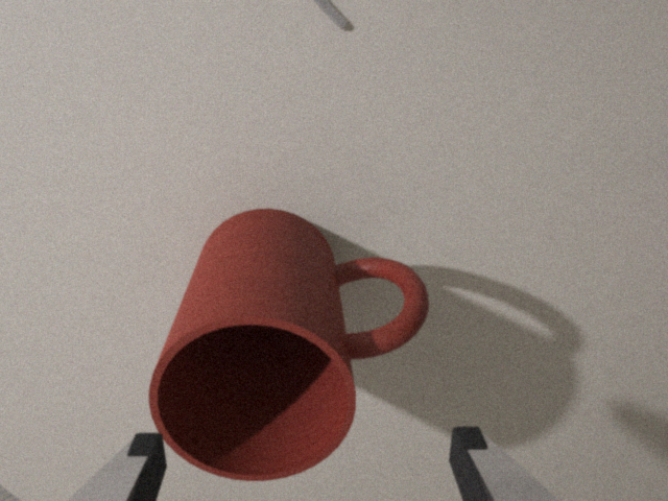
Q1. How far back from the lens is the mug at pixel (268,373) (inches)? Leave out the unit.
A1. 10

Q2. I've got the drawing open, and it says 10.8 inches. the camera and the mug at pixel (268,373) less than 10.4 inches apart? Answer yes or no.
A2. no

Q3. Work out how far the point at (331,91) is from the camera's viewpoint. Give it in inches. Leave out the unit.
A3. 10.3

